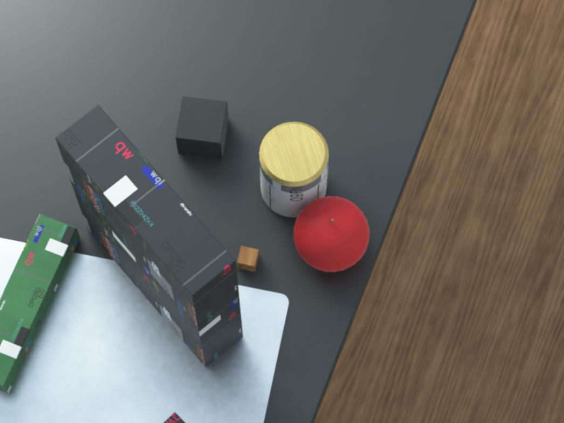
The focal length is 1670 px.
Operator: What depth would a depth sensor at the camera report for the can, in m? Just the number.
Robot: 1.77
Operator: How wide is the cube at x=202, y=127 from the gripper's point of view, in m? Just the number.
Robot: 0.05
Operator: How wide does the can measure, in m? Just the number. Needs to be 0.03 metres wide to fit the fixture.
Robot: 0.07
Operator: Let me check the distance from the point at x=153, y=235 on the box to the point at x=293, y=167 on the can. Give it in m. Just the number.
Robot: 0.25
